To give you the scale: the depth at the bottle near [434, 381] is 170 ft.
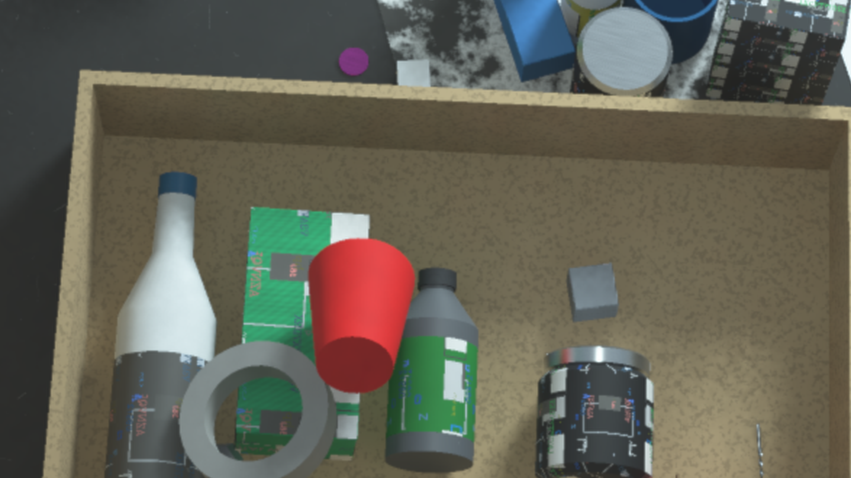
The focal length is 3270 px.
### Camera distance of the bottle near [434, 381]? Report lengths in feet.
About 8.1 ft, going by the photo. Is 170 ft a typo?

